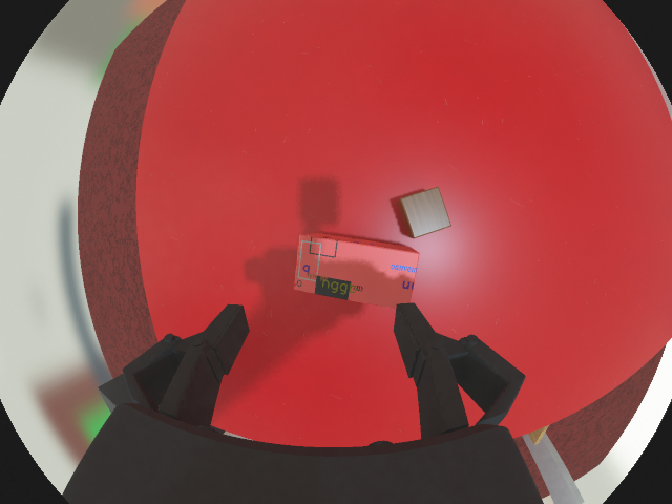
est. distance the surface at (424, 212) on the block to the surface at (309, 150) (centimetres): 12.8
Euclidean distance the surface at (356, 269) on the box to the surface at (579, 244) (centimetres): 27.3
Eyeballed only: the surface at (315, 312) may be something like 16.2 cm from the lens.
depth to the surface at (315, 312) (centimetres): 22.8
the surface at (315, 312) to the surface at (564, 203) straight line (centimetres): 30.9
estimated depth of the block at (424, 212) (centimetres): 16.6
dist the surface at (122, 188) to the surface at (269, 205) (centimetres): 254.2
